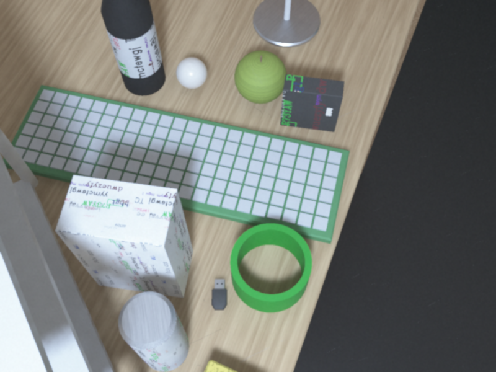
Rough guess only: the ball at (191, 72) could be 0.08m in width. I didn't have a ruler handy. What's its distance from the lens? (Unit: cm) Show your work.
Actual span: about 4.1 cm
Endpoints: (180, 83), (202, 62)
Apparent span = sqrt((202 - 180)^2 + (83 - 62)^2) = 30 px
Focal length: about 560 px
Distance from the camera = focal length * actual span / apparent span = 560 * 4.1 / 30 = 76.5 cm
